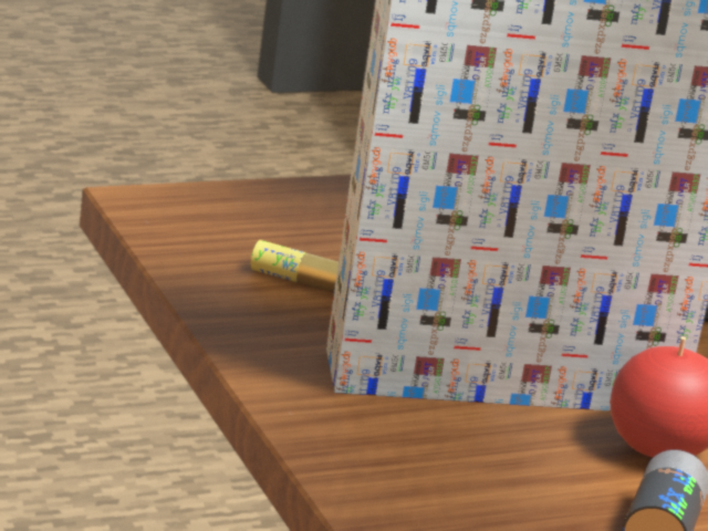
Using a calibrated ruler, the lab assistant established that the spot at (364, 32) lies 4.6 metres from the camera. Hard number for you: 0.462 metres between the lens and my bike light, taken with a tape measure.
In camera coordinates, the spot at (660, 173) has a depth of 1.359 metres.
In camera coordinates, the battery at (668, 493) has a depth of 1.268 metres.
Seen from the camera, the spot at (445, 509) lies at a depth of 1.295 metres.
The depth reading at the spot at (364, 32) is 4.6 metres.
